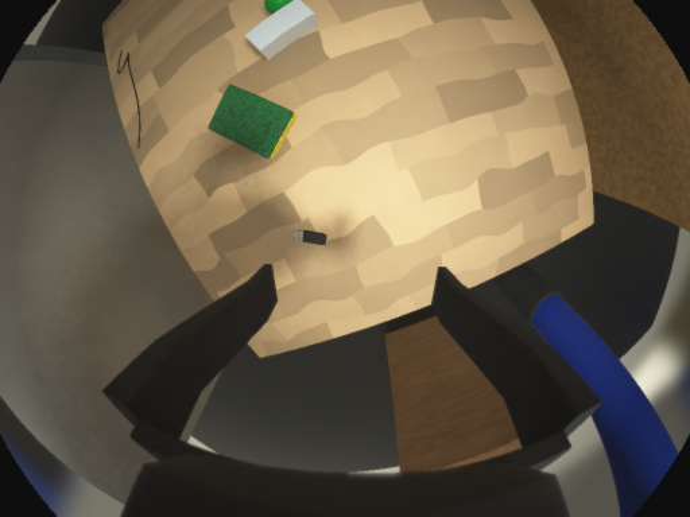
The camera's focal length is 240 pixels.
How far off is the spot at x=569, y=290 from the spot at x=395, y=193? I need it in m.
It comes to 2.115 metres.
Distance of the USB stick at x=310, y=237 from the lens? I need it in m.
Somewhere near 0.315 metres.
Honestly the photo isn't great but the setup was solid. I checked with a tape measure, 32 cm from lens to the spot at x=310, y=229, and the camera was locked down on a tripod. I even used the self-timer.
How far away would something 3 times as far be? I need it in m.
That comes to 0.96 metres.
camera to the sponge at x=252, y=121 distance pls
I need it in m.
0.239 metres from the camera.
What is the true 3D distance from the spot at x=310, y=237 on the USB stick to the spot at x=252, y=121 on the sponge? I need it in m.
0.167 metres
